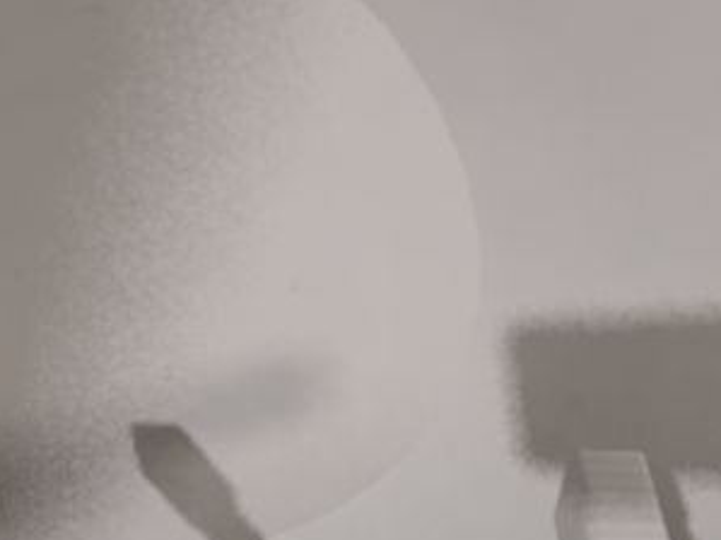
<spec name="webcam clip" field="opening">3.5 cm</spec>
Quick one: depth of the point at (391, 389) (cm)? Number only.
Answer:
15.5
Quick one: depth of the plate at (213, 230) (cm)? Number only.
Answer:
13.6
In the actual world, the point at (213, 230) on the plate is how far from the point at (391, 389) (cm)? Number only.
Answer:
4.2
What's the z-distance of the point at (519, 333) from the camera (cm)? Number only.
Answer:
14.4
